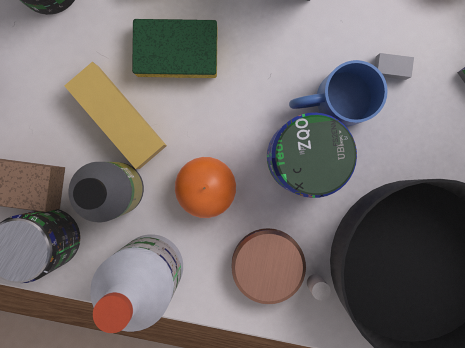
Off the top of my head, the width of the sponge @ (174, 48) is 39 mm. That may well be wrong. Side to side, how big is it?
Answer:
~65 mm.
